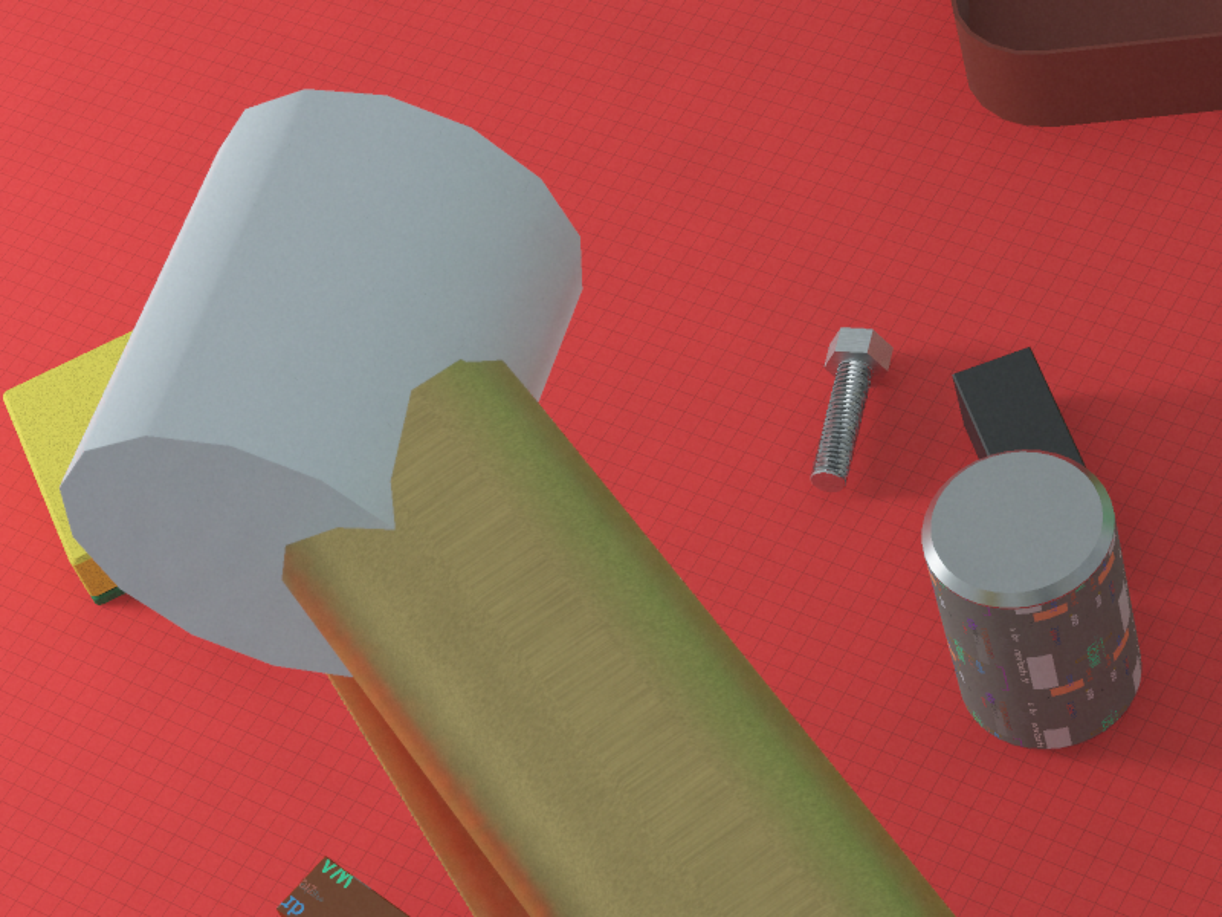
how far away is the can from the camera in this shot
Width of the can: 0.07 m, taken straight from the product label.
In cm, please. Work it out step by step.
Real span = 7.0 cm (as stated)
Edges: (943, 622), (1125, 577)
Apparent span = sqrt((1125 - 943)^2 + (622 - 577)^2) = 187 px
Focal length: about 3460 px
Depth = focal length * real span / apparent span = 3460 * 7.0 / 187 = 129.5 cm
